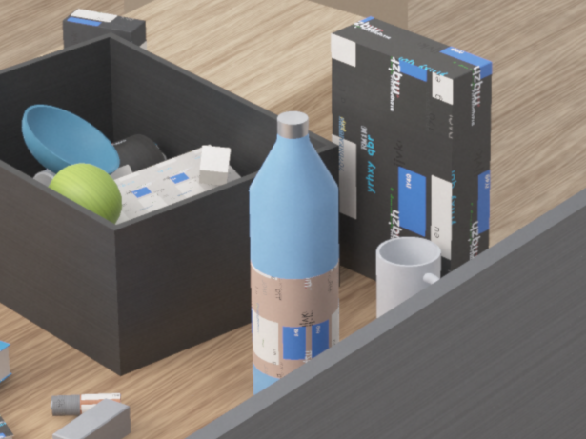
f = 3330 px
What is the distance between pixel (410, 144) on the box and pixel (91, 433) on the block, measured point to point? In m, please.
0.49
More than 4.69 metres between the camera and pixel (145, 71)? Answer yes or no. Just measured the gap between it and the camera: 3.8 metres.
No.
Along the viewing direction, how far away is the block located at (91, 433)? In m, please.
3.31
